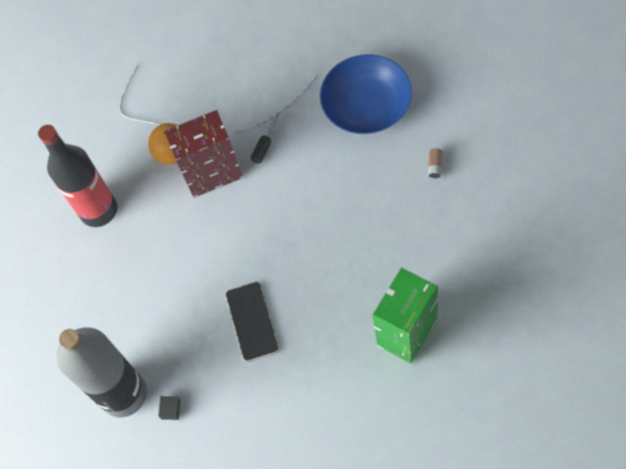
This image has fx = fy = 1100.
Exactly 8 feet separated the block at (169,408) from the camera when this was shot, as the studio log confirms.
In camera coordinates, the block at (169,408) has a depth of 8 feet.
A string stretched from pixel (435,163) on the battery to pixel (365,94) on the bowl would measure 1 foot.
